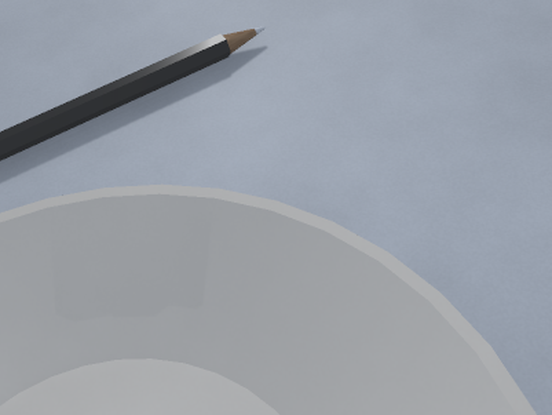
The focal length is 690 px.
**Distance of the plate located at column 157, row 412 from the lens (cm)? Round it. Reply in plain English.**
The range from the camera to the plate located at column 157, row 412 is 14 cm.

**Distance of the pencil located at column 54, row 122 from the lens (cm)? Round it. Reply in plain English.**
Relative to the camera, the pencil located at column 54, row 122 sits at a depth of 20 cm.

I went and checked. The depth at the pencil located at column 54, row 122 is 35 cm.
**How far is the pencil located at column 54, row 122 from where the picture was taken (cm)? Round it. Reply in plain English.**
The pencil located at column 54, row 122 is at a depth of 35 cm.

